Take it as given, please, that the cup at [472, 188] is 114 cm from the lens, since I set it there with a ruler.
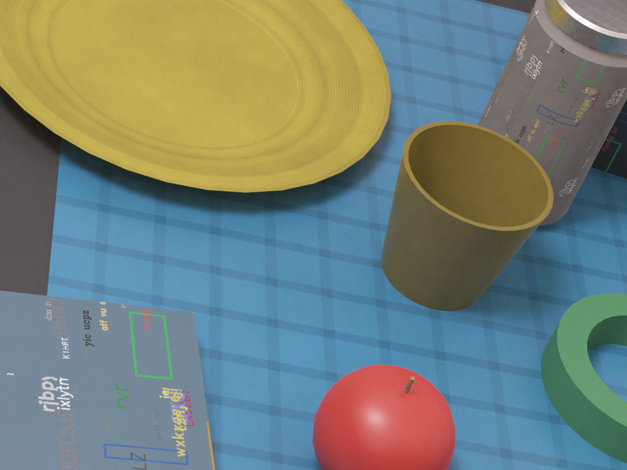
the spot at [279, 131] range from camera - 118 cm
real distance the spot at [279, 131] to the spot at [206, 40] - 9 cm
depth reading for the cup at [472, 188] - 114 cm
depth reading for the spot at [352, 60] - 124 cm
